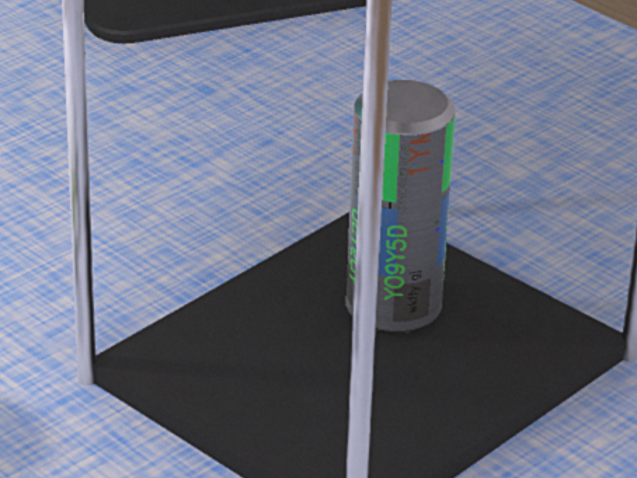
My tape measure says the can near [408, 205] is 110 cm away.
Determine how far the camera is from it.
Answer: 110 cm
